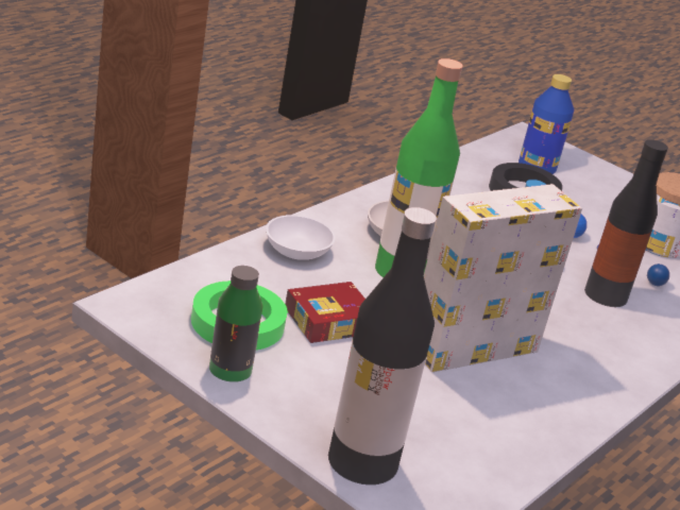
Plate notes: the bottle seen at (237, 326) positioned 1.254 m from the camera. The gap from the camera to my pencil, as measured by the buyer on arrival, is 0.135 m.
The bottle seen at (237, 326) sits 1.254 m from the camera.
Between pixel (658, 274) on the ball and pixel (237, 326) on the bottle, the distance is 0.633 m.
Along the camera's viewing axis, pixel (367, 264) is 1.547 m out.
